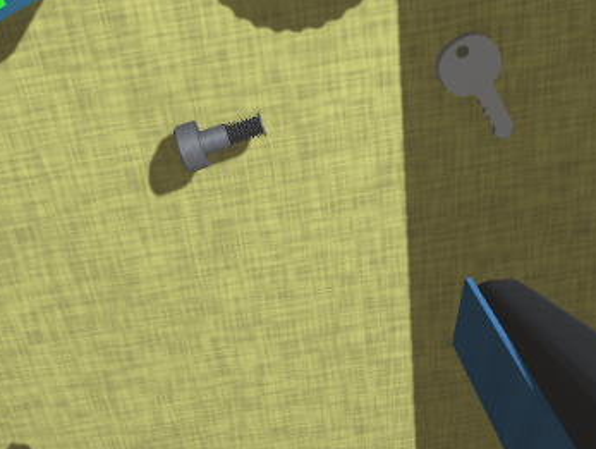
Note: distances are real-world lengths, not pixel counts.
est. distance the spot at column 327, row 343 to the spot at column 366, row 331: 16 mm
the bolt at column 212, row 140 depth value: 214 mm
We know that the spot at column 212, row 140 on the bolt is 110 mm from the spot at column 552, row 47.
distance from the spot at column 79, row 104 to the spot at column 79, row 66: 12 mm
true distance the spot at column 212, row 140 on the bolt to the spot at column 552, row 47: 110 mm
